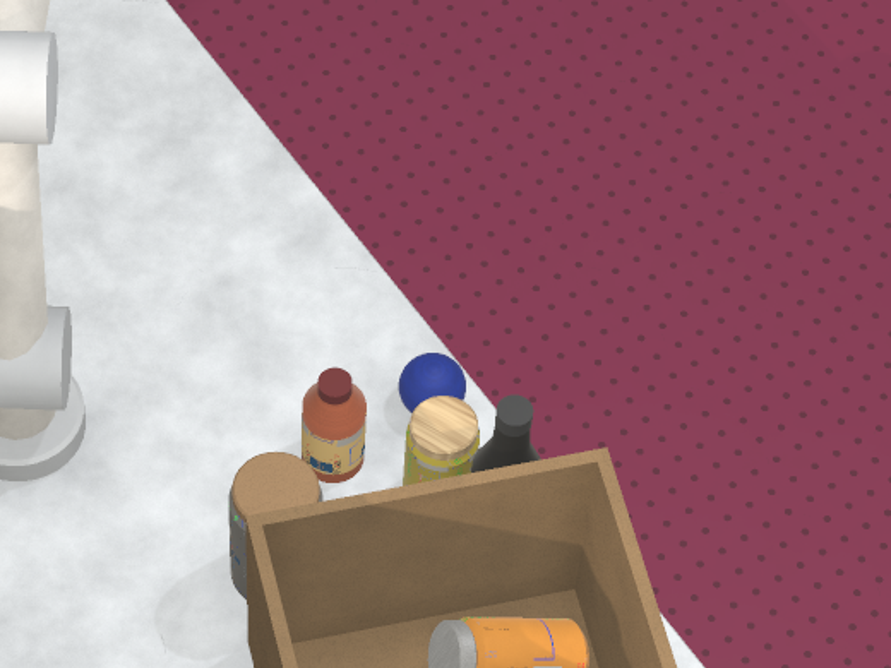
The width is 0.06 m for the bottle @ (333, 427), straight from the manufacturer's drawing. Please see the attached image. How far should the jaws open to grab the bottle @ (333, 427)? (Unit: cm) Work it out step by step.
Physical span: about 6.0 cm (as stated)
Answer: 6.0 cm
